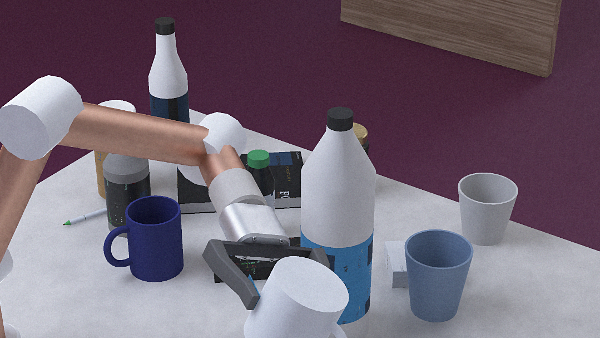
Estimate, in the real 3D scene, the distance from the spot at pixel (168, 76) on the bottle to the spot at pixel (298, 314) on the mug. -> 70.2 centimeters.
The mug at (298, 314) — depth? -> 110.1 centimeters.
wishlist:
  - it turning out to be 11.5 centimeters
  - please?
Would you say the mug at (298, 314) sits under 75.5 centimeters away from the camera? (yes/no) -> No.
